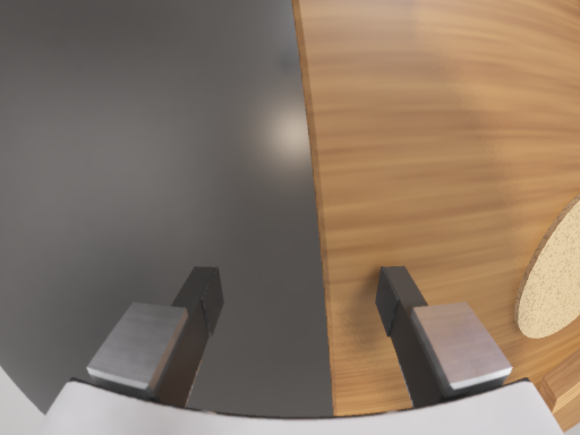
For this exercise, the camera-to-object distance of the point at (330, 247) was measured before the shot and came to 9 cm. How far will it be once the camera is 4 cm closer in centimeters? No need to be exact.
5 cm
